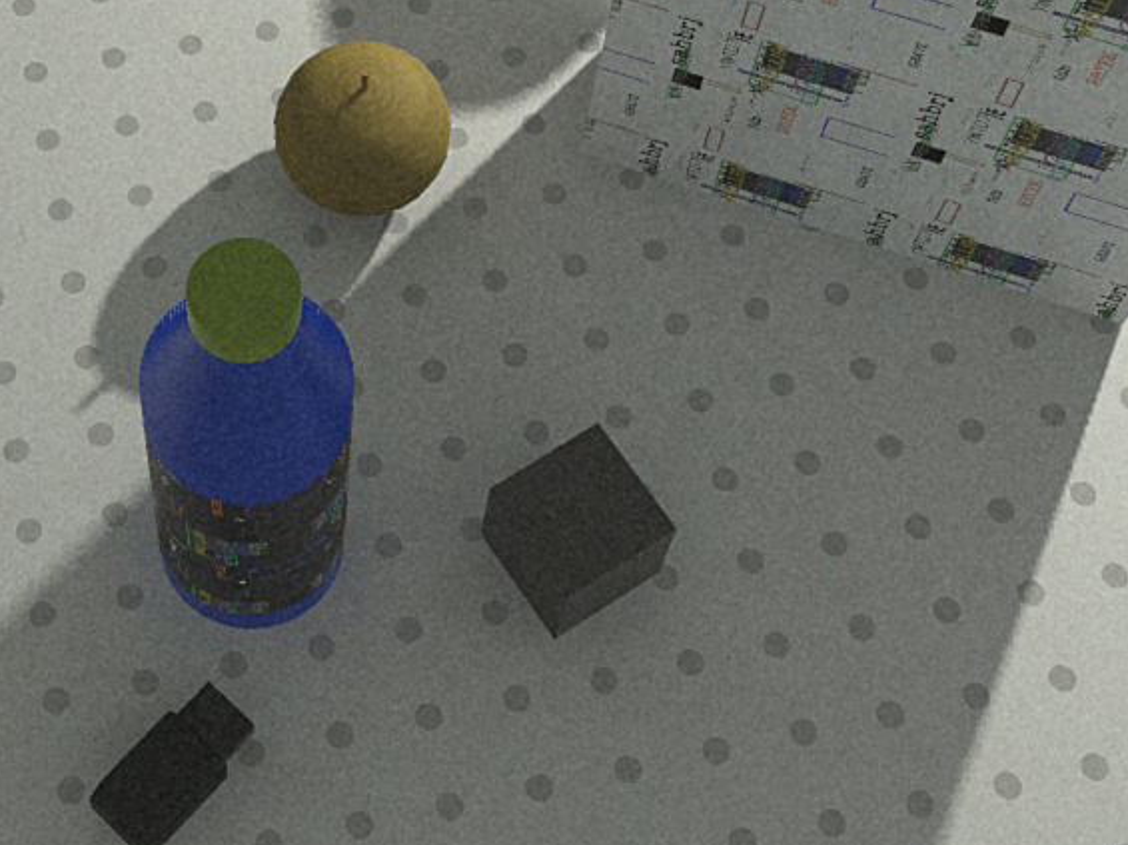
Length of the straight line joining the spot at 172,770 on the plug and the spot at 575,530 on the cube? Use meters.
~0.143 meters

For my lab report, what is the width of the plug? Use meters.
~0.027 meters

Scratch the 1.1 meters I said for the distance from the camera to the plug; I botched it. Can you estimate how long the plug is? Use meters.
~0.051 meters

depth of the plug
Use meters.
~0.751 meters

